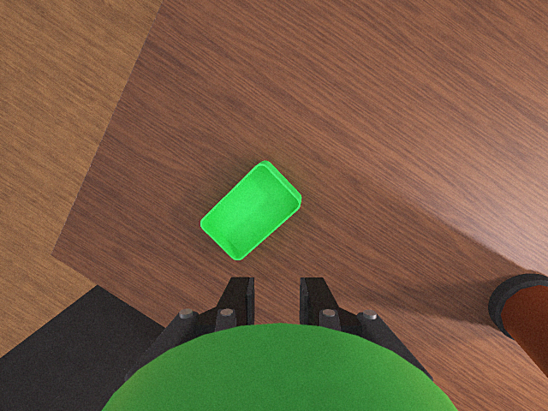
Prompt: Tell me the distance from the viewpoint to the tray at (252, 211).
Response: about 41.9 centimeters

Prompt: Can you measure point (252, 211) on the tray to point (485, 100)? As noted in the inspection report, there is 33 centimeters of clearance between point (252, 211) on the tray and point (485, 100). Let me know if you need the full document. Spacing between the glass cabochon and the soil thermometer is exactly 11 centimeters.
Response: 33 centimeters

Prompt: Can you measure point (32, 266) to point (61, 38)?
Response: about 106.1 centimeters

